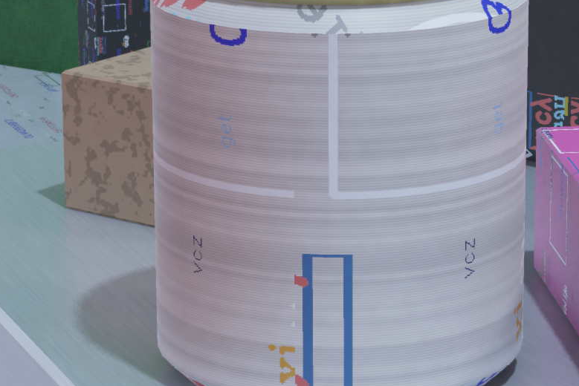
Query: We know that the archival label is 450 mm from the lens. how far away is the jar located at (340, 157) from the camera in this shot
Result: 623 mm
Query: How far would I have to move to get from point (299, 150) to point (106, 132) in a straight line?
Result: 184 mm
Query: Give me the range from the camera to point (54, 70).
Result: 4479 mm
